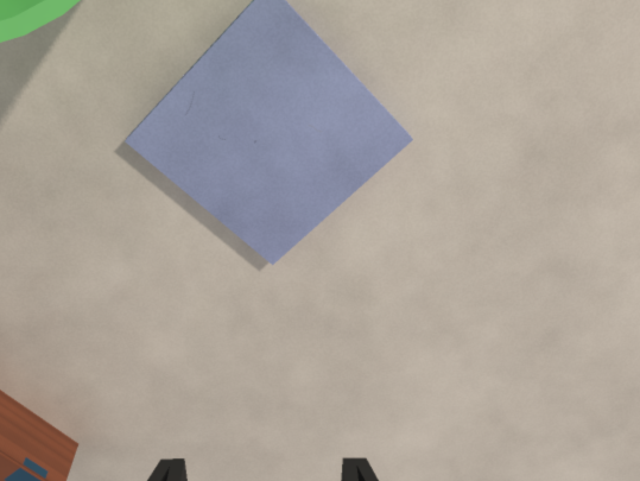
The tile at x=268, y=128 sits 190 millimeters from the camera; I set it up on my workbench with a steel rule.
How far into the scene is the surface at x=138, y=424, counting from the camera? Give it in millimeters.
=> 247 millimeters.
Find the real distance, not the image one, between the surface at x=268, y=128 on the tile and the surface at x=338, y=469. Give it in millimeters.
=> 158 millimeters.
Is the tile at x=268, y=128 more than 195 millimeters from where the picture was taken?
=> No.
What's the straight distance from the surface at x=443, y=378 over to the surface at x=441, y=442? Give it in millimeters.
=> 36 millimeters.
